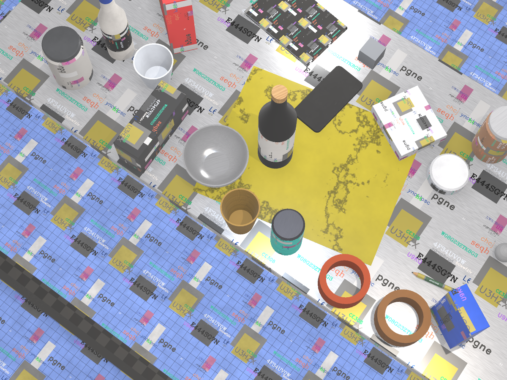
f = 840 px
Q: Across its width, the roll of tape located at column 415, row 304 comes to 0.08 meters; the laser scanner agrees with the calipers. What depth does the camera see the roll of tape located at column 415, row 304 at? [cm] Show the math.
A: True size = 8.0 cm (your figure)
Edges: (382, 338), (422, 297)
Size in the image = √((422 - 382)² + (338 - 297)²) = 57 px
Depth = focal length · true size / size in the image = 840 · 8.0 / 57 = 117.9 cm
